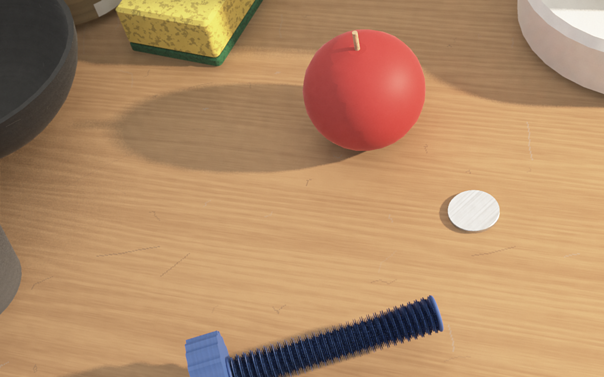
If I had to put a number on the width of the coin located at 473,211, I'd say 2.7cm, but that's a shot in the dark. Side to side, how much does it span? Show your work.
Distance: about 40.9 cm
Edge pixels: (448, 211), (499, 211)
Size in pixels = 499 - 448 = 51 px
Focal length: about 890 px
Real size = distance * size in pixels / focal length = 40.9 * 51 / 890 = 2.3 cm
